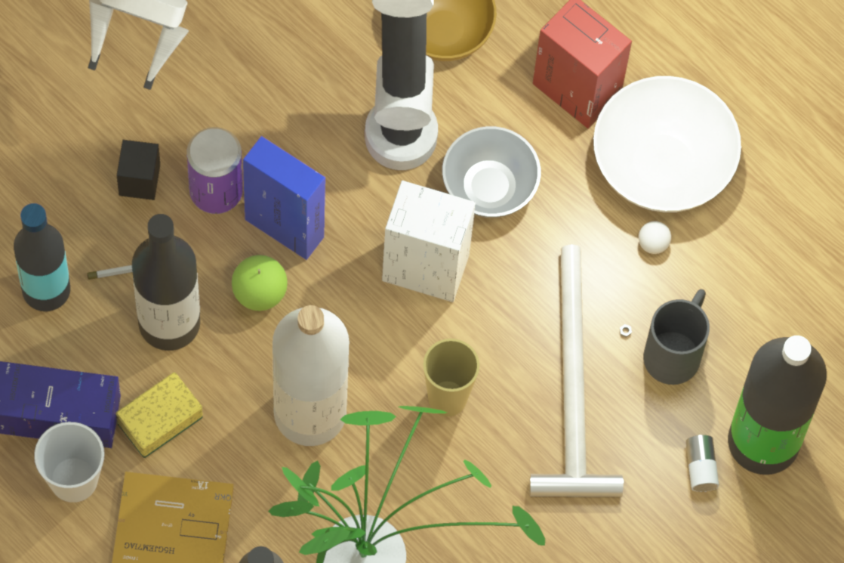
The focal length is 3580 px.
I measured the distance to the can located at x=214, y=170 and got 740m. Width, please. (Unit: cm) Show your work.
740m can't be right, so I'll go by the picture.
Depth ≈ 431.9 cm
Edge pixels: (188, 171), (242, 169)
Size in pixels = √((242 - 188)² + (171 - 169)²) = 54 px
Real size = depth × size in pixels / focal length = 431.9 × 54 / 3580 = 6.5 cm
